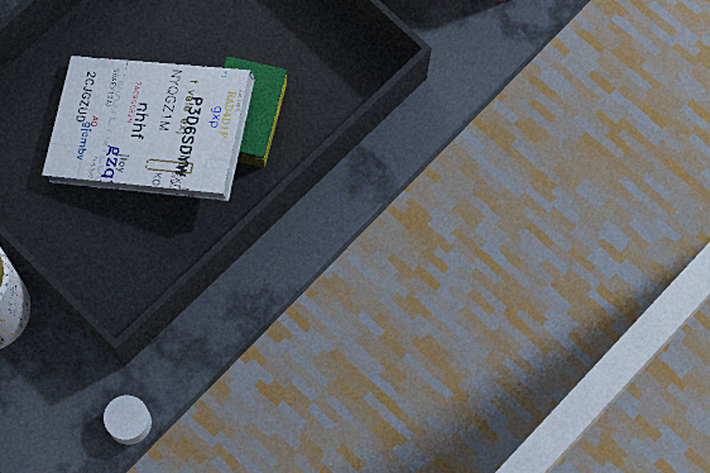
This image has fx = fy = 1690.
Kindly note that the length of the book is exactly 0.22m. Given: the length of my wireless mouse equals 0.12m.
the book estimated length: 0.22m
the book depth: 1.91m
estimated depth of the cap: 1.85m
